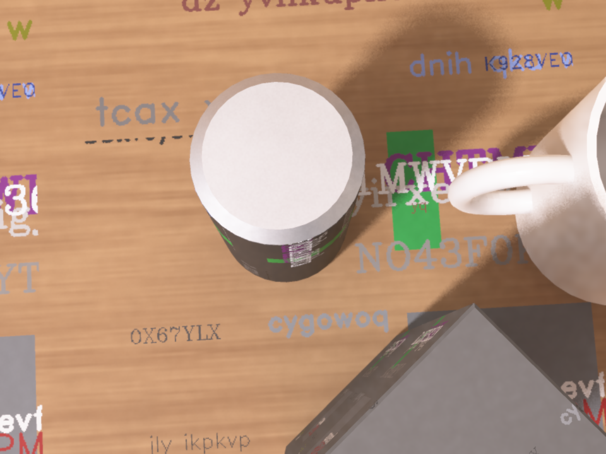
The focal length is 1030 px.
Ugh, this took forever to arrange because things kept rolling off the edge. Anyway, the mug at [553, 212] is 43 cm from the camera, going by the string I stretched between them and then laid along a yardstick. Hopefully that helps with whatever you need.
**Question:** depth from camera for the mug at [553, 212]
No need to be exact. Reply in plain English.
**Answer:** That's given as 43 cm.

